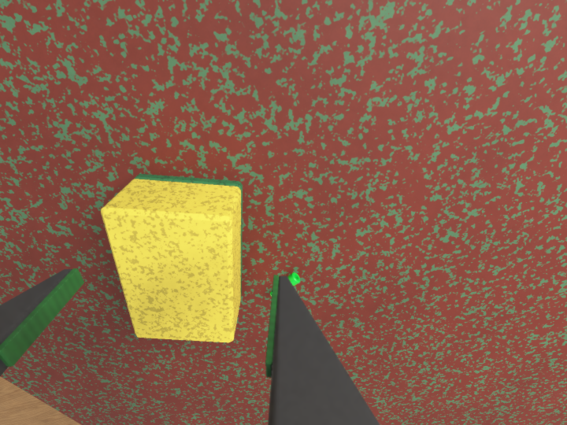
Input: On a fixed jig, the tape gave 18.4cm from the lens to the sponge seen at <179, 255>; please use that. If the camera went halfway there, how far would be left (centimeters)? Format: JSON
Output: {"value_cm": 9.2}
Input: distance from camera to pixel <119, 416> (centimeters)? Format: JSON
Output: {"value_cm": 39.6}
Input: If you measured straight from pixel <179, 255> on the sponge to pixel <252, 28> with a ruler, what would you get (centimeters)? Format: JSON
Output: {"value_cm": 14}
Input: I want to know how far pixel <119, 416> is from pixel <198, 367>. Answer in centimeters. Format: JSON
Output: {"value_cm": 16.9}
